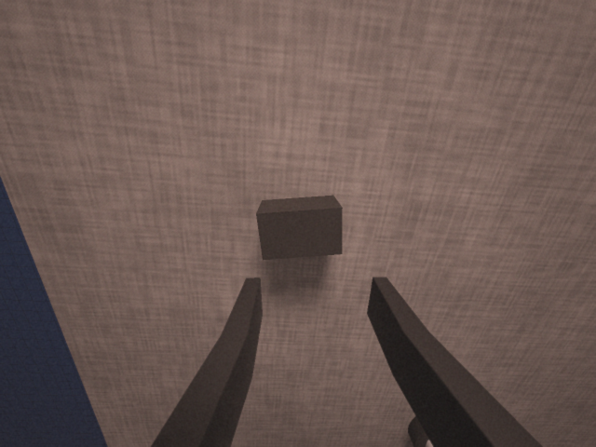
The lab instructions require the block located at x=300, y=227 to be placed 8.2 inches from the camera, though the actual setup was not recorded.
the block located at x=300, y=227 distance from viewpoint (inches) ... 5.9
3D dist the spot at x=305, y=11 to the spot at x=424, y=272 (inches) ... 8.5
